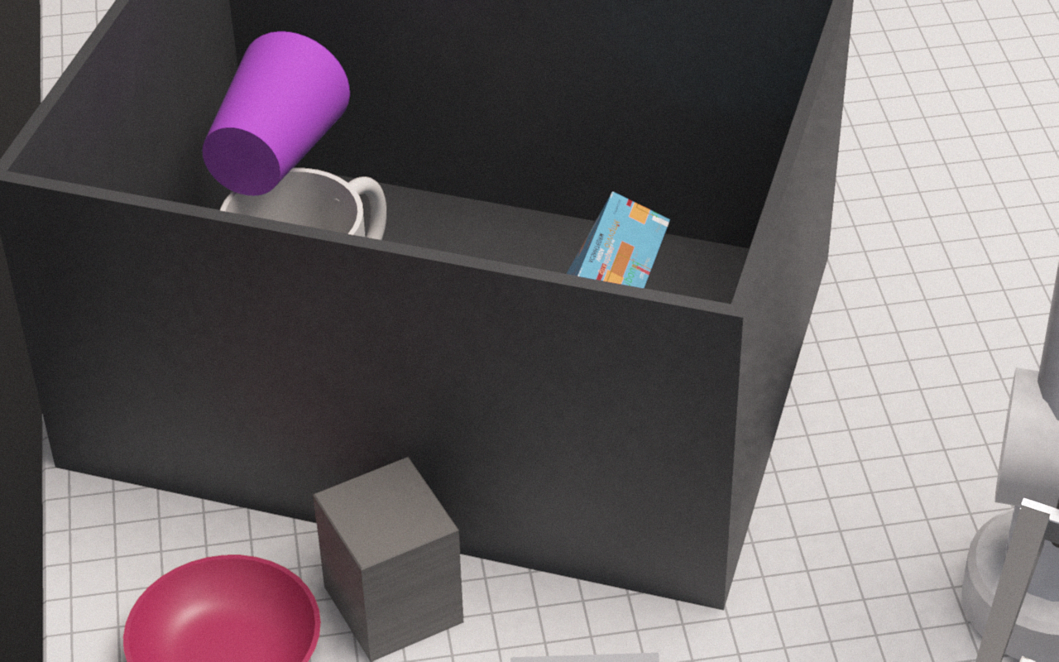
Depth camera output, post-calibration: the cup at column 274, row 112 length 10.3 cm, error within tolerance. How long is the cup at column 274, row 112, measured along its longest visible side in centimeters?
10.3 cm

